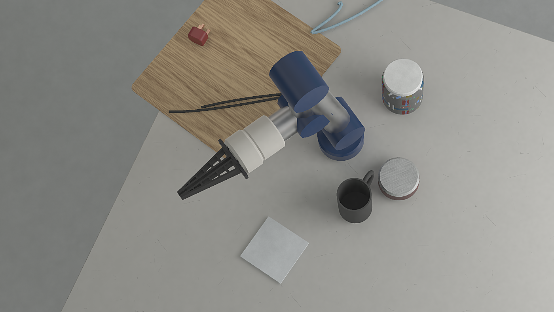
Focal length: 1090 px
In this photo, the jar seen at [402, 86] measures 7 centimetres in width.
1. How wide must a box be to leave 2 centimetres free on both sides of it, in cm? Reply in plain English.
That would be 11 centimetres.
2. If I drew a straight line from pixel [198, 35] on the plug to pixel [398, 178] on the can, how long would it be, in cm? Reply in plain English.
45 centimetres
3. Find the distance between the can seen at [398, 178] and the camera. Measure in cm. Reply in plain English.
185 centimetres from the camera.
